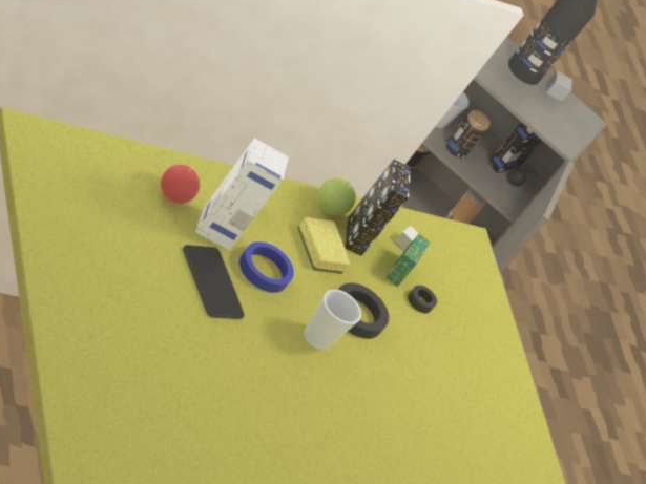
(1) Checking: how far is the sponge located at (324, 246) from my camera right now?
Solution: Approx. 4.23 m
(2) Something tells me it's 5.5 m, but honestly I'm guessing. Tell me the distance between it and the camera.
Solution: Approx. 4.23 m
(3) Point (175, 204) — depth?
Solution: Approx. 4.15 m
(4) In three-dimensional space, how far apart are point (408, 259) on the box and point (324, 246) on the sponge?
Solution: Approx. 0.17 m
